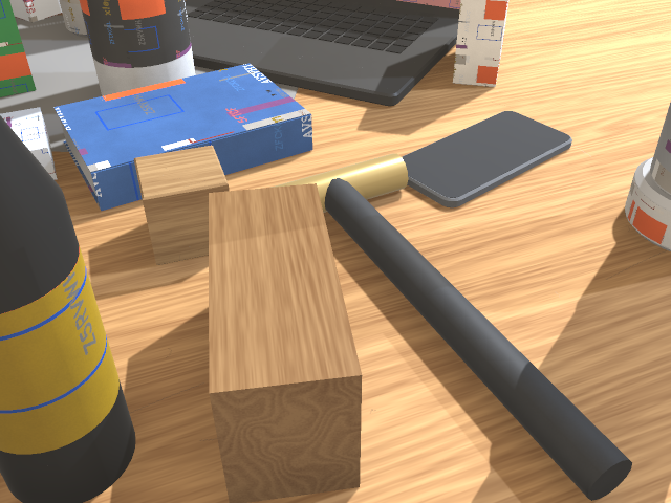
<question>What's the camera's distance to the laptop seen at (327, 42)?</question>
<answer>70.8 centimeters.</answer>
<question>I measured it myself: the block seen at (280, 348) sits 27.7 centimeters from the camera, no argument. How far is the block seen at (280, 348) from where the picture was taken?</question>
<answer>That's 27.7 centimeters.</answer>
